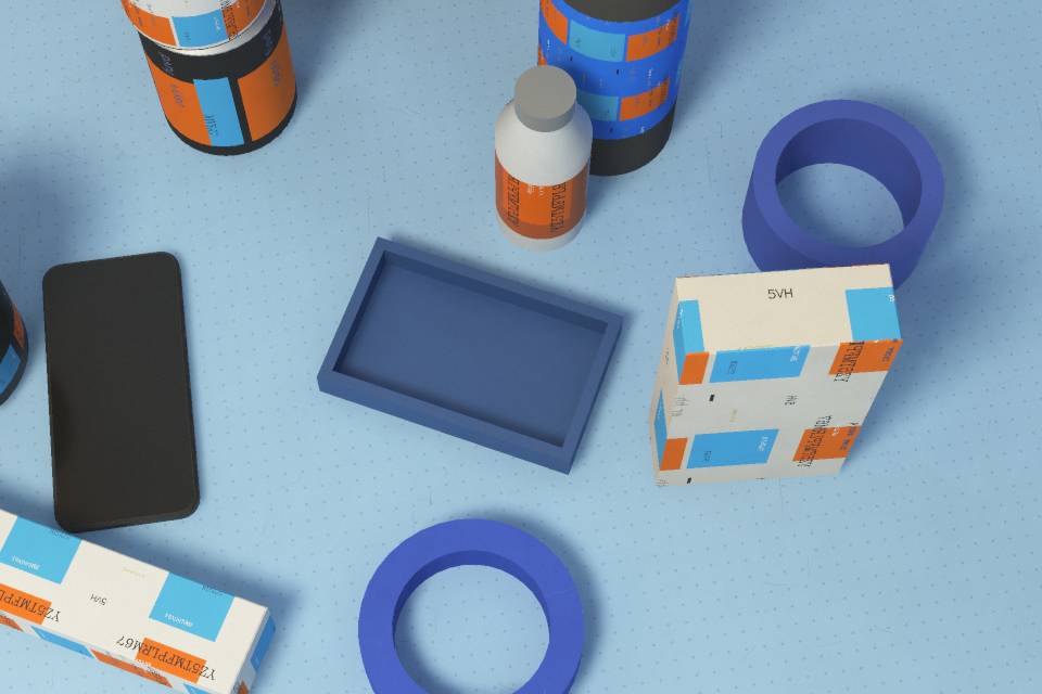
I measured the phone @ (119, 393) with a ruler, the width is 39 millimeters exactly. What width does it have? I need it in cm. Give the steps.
Real span = 3.9 cm, as given
No estimate is needed, so the answer is 3.9 cm.
